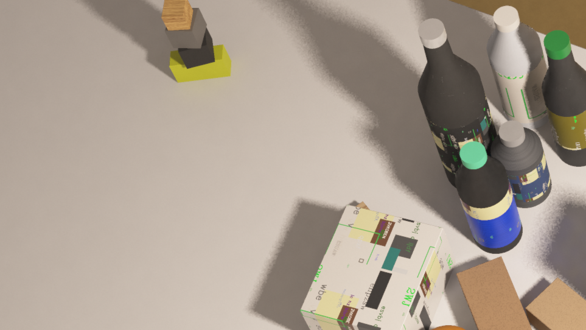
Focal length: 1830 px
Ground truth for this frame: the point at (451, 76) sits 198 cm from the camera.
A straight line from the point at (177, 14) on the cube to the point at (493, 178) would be 47 cm long.
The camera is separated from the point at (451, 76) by 198 cm.
